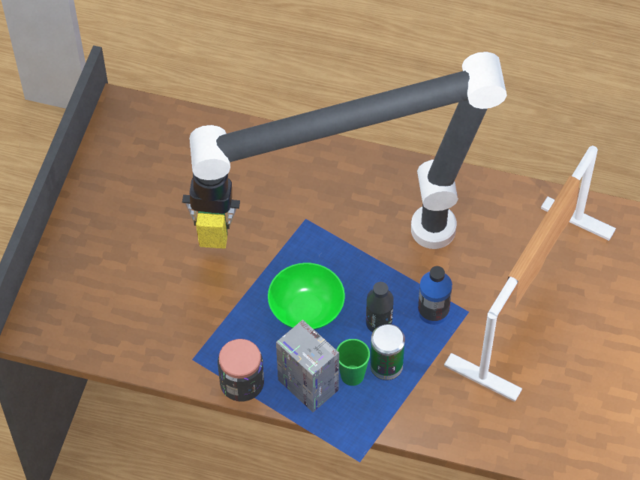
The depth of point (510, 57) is 499 cm.
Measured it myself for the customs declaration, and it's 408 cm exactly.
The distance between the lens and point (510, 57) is 408 cm.
